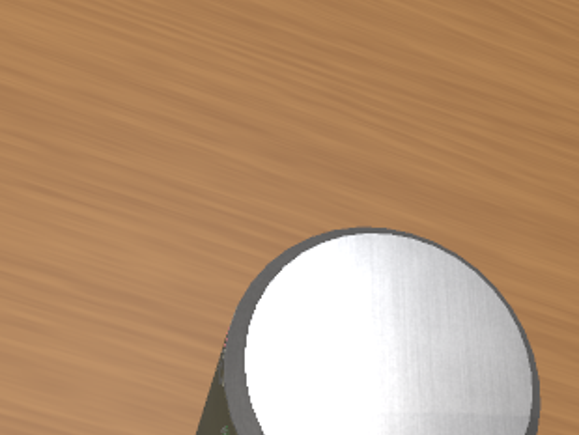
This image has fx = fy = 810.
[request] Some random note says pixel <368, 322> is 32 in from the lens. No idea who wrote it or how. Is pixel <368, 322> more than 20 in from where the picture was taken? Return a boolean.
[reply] false
